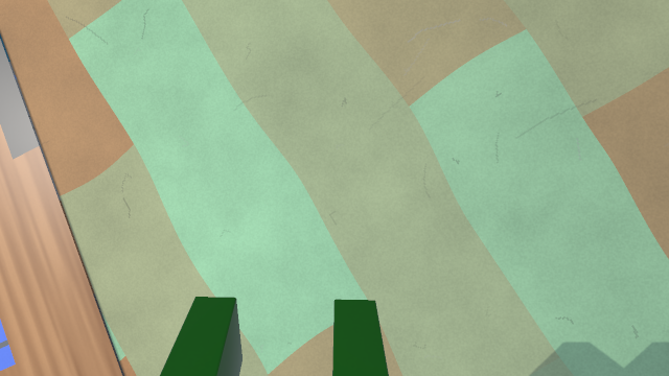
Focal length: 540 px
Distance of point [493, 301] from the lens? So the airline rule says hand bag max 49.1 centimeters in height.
~17.5 centimeters.
